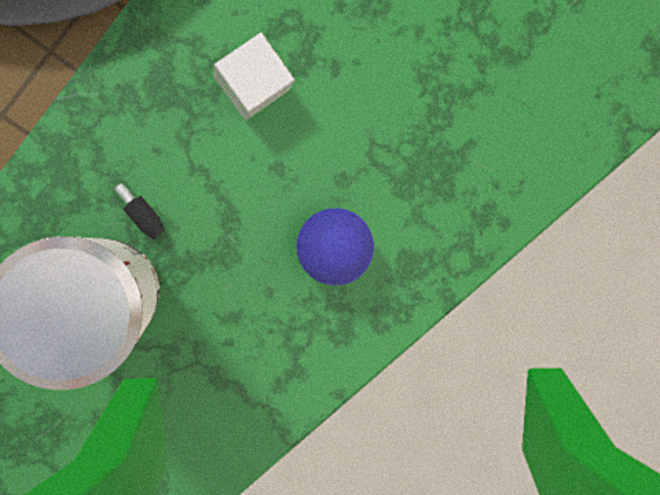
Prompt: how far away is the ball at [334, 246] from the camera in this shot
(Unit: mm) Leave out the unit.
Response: 375

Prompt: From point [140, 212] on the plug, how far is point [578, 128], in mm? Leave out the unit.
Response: 248

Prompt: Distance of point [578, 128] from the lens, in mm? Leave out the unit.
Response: 439

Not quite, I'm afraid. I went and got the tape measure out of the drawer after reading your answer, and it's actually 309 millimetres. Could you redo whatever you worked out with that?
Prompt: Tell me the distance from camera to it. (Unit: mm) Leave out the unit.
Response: 309

